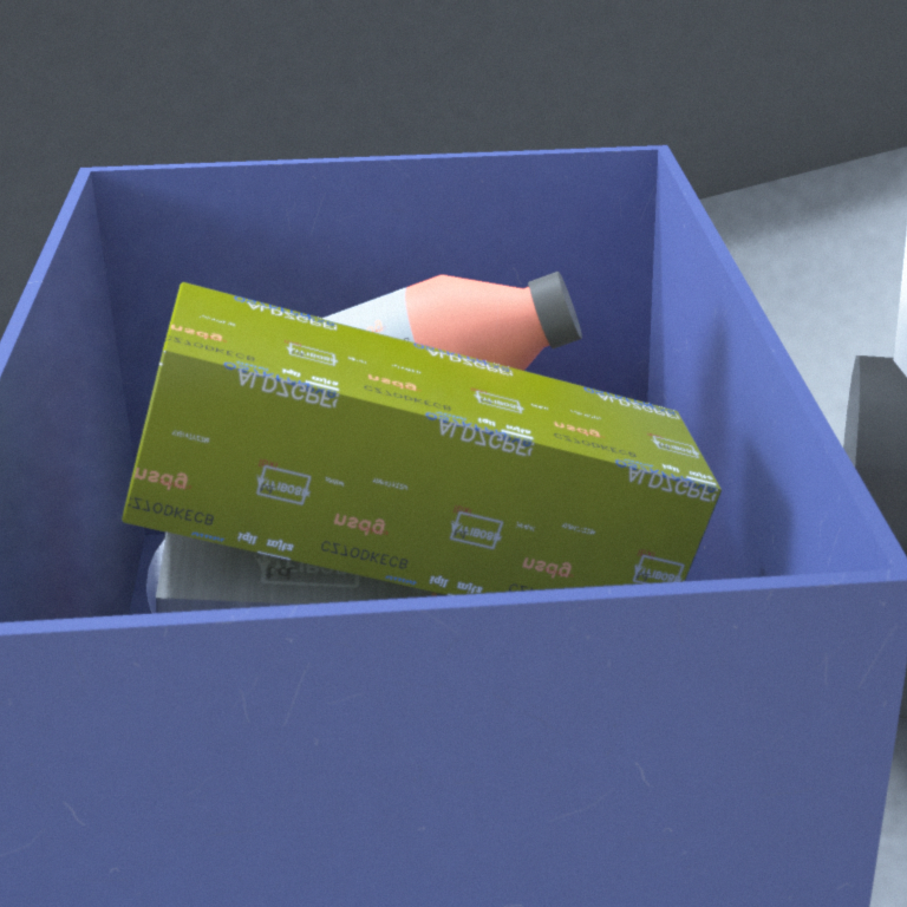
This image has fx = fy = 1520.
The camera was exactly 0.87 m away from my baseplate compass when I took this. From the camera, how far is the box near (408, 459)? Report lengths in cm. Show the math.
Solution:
Real span ~ 20.2 cm
Edge pixels: (150, 401), (702, 539)
Span in pixels = sqrt((702 - 150)**2 + (539 - 401)**2) = 569 px
Depth = focal length * real span / span in pixels = 1520 * 20.2 / 569 = 54.0 cm
